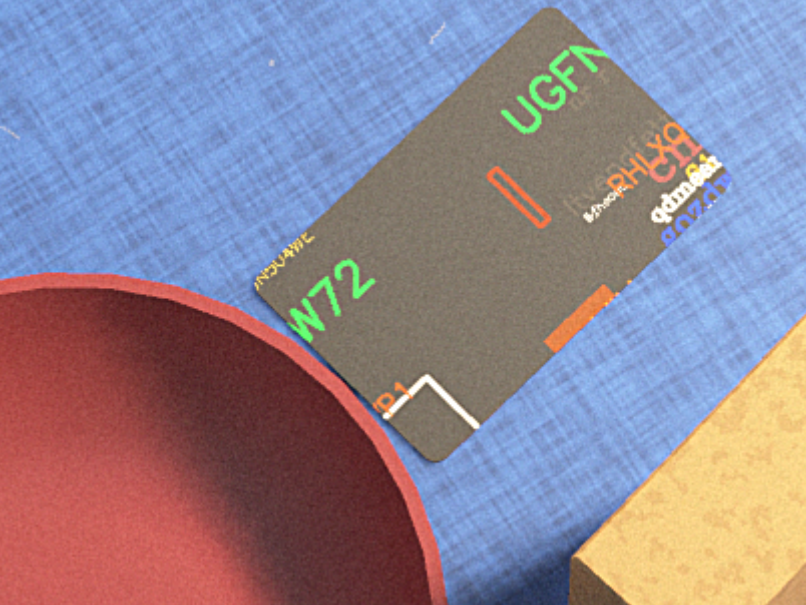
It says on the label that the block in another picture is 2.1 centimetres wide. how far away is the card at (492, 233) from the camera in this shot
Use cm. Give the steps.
Real span ≈ 5.3 cm
Endpoints: (403, 139), (582, 326)
Span in pixels = sqrt((582 - 403)^2 + (326 - 139)^2) = 259 px
Focal length ≈ 5730 px
Depth = focal length * real span / span in pixels = 5730 * 5.3 / 259 = 117.3 cm
